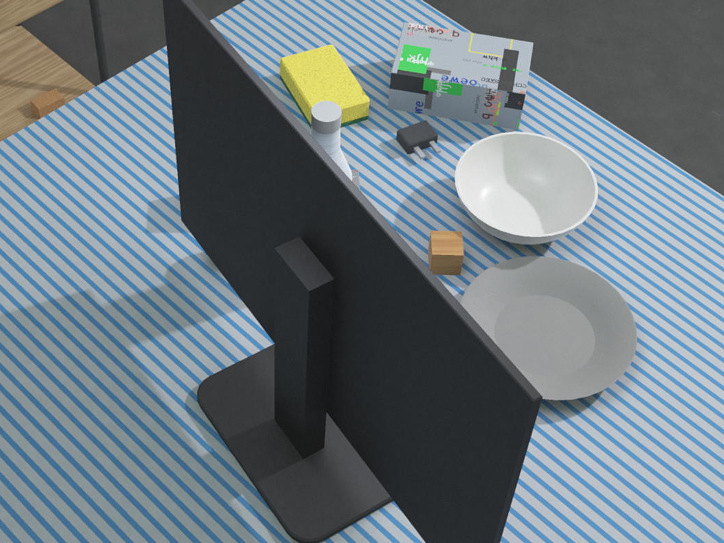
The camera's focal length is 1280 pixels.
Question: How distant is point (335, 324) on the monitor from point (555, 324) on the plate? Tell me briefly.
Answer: About 37 cm apart.

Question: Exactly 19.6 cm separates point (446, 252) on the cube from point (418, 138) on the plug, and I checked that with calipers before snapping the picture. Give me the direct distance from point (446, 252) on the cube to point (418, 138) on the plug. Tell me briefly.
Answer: 19.6 cm, going by the figure you gave.

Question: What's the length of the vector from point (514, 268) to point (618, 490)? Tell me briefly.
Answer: Straight line: 28.4 cm.

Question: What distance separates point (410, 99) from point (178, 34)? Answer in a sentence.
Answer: It comes to 49.7 cm.

